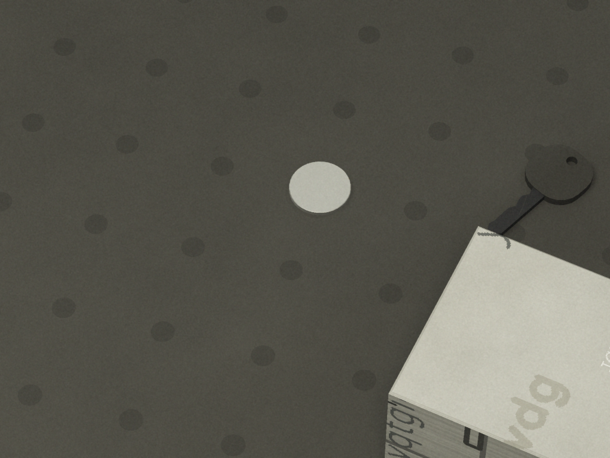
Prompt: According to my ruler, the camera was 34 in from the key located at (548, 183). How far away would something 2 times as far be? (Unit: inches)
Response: 68 in

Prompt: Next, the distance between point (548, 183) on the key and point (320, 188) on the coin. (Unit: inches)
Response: roughly 3.2 in

